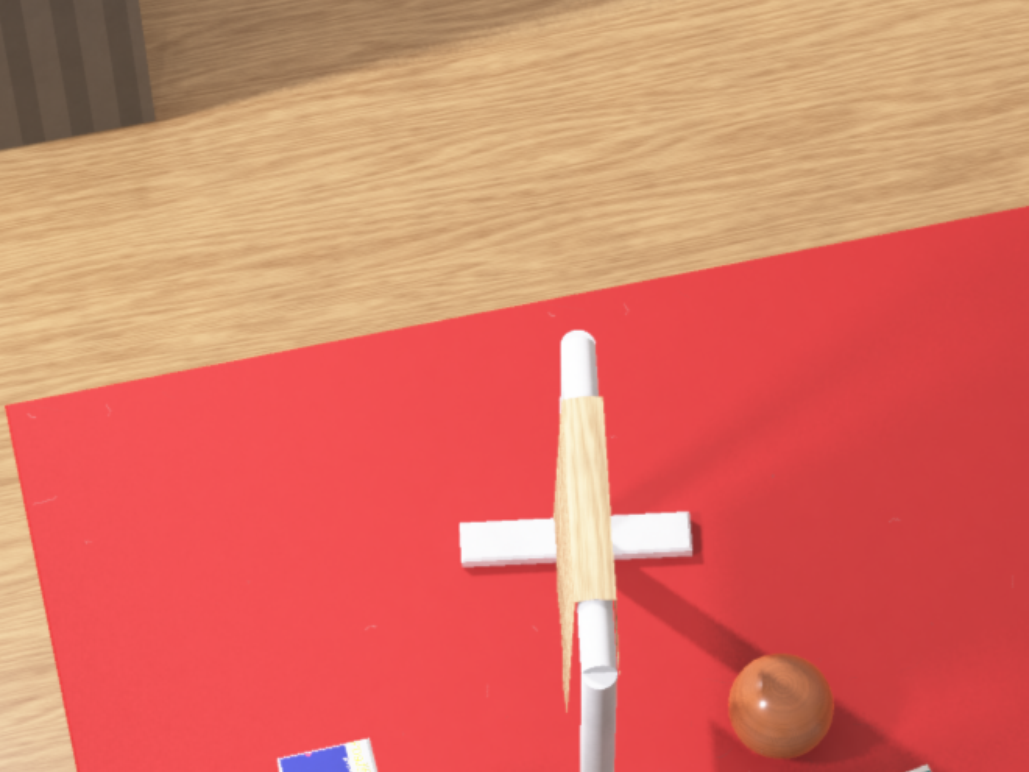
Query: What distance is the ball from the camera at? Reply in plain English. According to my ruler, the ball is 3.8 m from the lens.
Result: Relative to the camera, the ball sits at a depth of 3.8 m.
